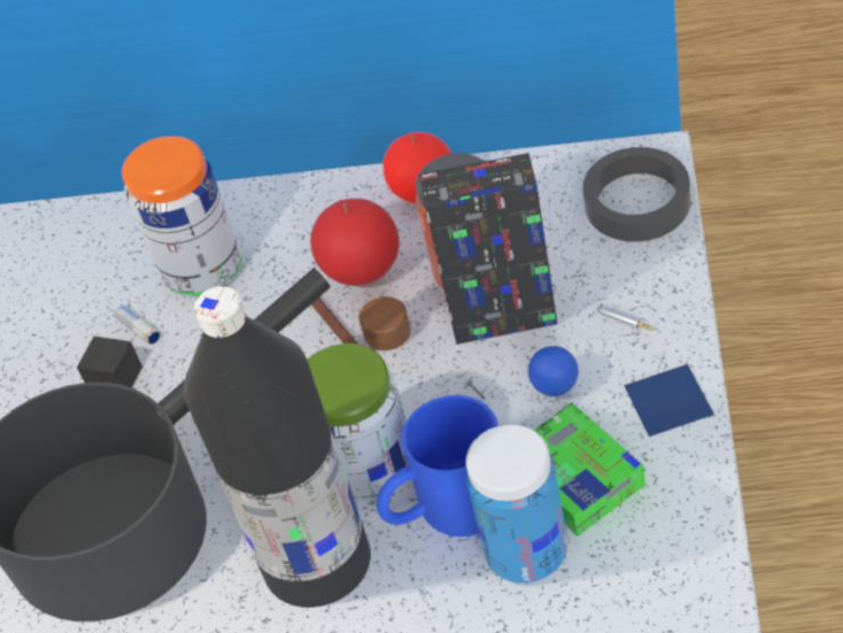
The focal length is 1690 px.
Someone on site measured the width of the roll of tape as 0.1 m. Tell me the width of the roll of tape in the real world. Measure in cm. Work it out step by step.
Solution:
True size = 10.0 cm, as given
Answer: 10.0 cm
